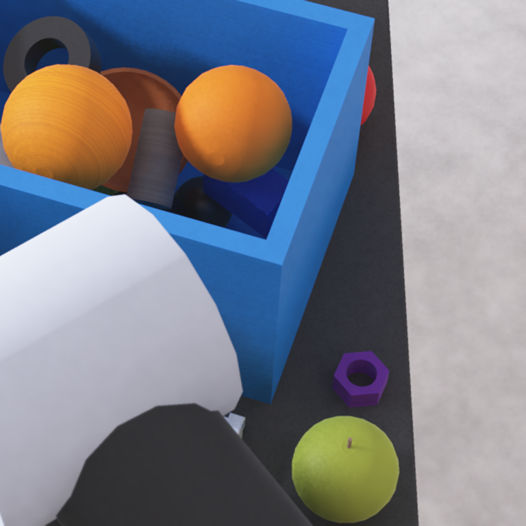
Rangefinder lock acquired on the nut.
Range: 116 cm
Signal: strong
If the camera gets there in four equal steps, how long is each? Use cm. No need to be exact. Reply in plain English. That comes to 29 cm.
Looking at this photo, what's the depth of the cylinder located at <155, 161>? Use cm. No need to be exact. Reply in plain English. The camera is 113 cm from the cylinder located at <155, 161>.
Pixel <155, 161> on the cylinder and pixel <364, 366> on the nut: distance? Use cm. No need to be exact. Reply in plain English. I get 20 cm.
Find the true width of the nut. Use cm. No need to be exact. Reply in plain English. 3 cm
